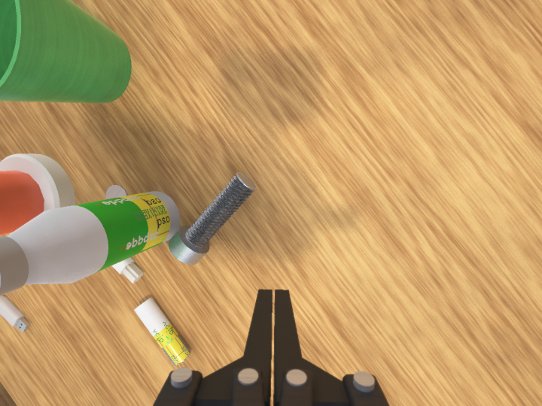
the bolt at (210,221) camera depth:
241 millimetres.
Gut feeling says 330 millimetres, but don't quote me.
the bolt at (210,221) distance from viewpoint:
241 millimetres.
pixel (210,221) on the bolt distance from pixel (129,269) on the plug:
109 millimetres.
